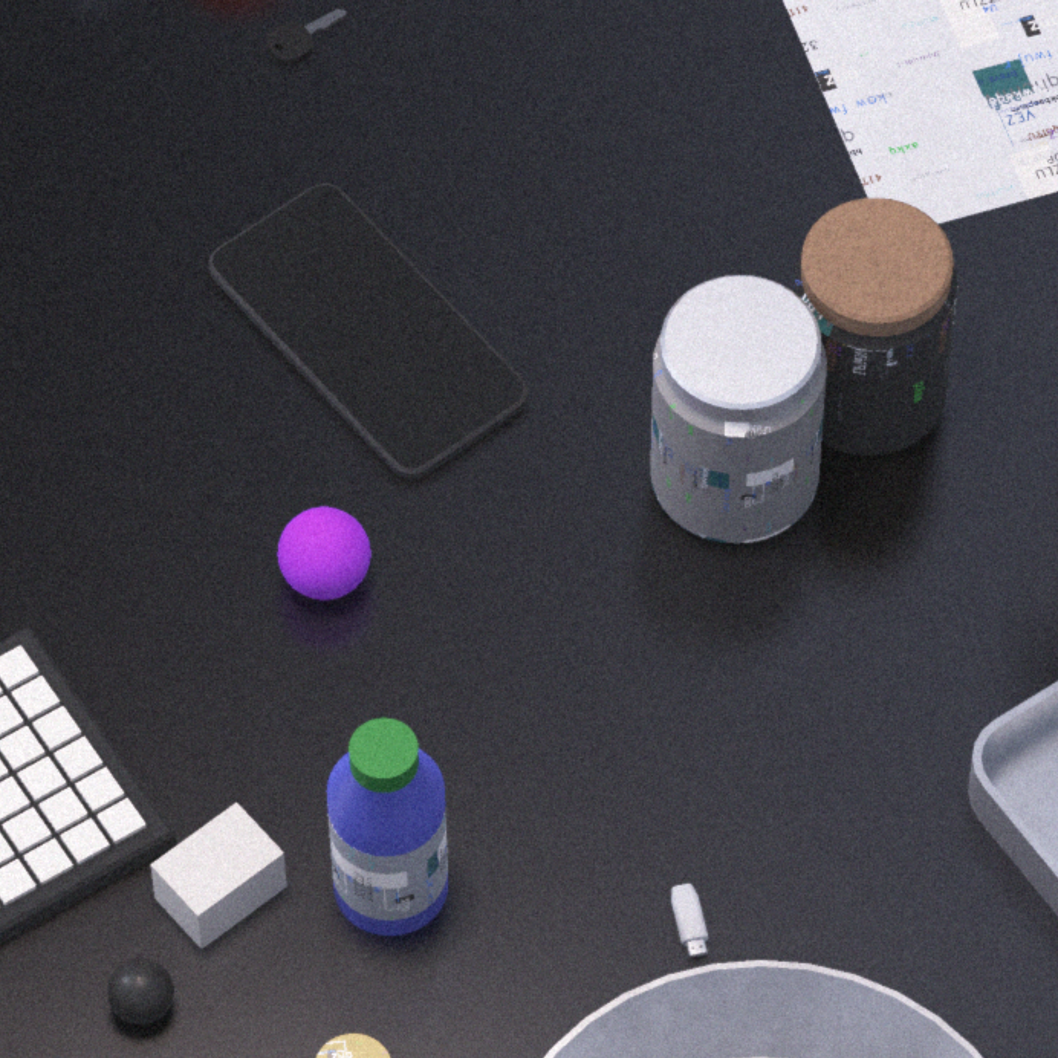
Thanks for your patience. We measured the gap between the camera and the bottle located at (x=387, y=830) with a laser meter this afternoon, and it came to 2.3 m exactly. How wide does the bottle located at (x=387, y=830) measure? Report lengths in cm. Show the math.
Distance from the camera ≈ 230.0 cm (your figure)
Edge pixels: (330, 829), (446, 825)
Size in pixels = √((446 - 330)² + (829 - 825)²) = 116 px
Focal length ≈ 5800 px
Real size = distance from the camera × size in pixels / focal length = 230.0 × 116 / 5800 = 4.6 cm
